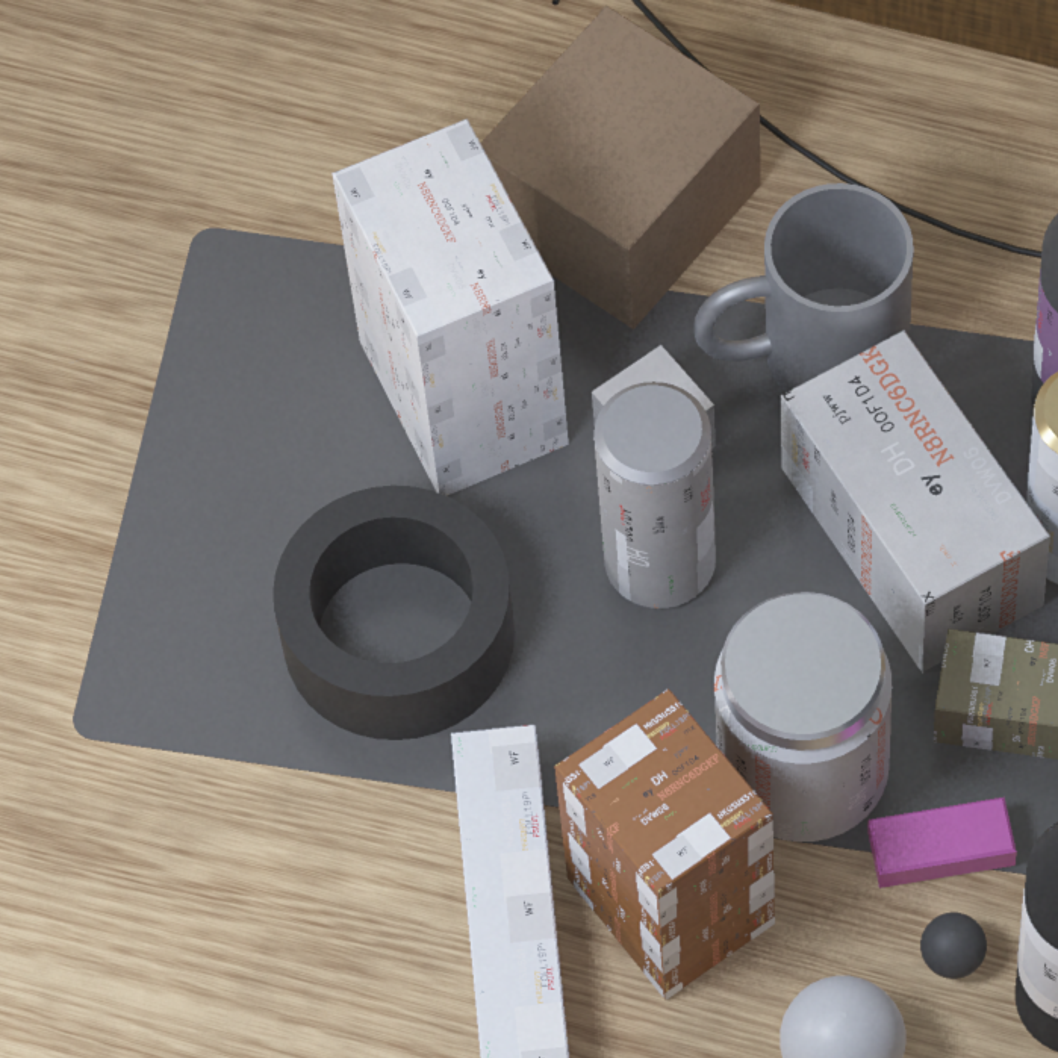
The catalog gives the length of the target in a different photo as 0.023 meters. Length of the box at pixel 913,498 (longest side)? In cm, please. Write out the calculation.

Depth ≈ 234.6 cm
Edge pixels: (826, 372), (1001, 626)
Span in the image = sqrt((1001 - 826)^2 + (626 - 372)^2) = 308 px
Focal length ≈ 4990 px
Physical span = depth * span in the image / focal length = 234.6 * 308 / 4990 = 14.5 cm
